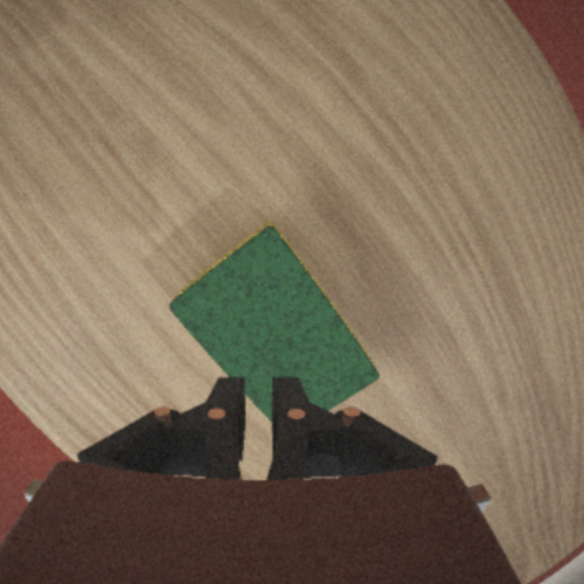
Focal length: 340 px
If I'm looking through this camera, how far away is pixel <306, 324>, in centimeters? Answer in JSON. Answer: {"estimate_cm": 17.4}
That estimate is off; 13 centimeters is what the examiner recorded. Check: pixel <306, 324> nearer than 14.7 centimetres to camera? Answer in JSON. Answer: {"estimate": true}
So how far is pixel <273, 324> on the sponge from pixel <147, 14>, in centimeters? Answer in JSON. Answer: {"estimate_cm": 15.4}
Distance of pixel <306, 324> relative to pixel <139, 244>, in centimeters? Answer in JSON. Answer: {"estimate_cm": 8.2}
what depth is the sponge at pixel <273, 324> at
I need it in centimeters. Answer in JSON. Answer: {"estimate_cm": 12.9}
